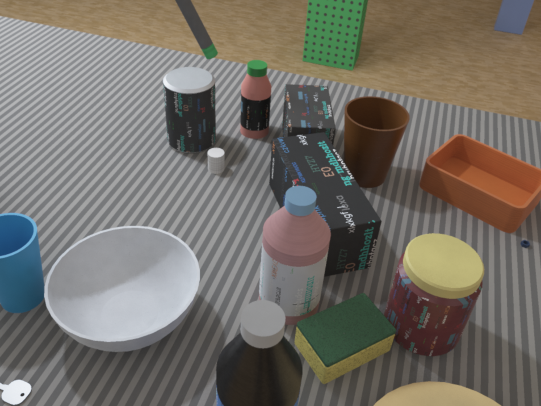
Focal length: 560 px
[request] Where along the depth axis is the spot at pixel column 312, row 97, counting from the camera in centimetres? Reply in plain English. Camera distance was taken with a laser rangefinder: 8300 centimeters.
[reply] That 8300 centimeters doesn't fit this picture. I'd estimate 83.8 centimeters.
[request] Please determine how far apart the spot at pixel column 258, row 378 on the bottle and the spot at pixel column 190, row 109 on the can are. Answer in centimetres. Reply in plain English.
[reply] roughly 48.5 centimeters
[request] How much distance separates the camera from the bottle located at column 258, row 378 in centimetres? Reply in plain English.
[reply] The bottle located at column 258, row 378 sits about 38.8 centimeters away.
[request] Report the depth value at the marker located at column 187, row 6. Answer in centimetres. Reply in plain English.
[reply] I'd estimate 56 centimeters.
